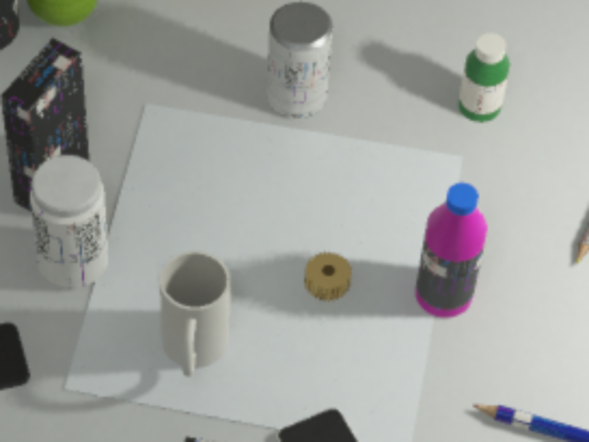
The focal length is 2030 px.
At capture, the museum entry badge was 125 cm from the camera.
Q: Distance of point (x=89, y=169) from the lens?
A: Around 199 cm.
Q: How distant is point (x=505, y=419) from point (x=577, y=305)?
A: Around 16 cm.
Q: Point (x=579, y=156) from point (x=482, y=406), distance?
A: Around 34 cm.
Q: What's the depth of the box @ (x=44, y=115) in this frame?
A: Around 201 cm.
